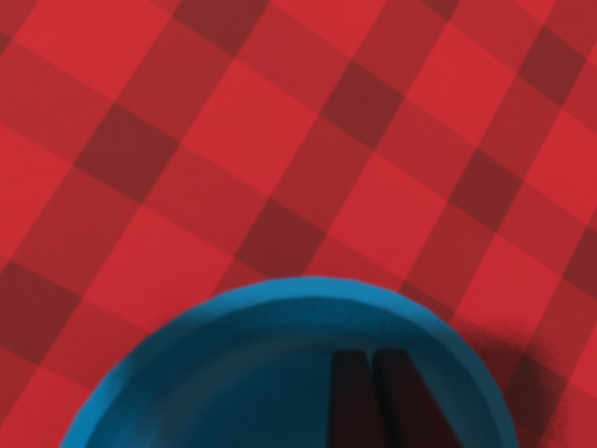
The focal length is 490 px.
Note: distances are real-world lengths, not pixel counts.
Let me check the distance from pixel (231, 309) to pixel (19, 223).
Approximately 3.8 cm.
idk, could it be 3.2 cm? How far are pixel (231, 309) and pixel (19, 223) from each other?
Approximately 3.8 cm.
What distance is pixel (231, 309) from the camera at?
Approximately 7.2 cm.
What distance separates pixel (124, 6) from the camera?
Approximately 8.4 cm.
